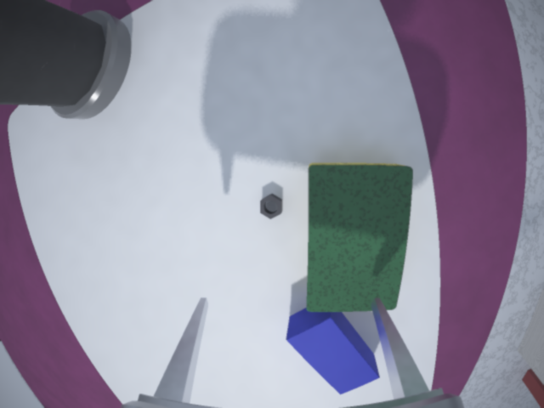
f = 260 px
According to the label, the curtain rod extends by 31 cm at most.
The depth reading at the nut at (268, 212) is 15.9 cm.
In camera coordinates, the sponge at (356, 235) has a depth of 13.5 cm.
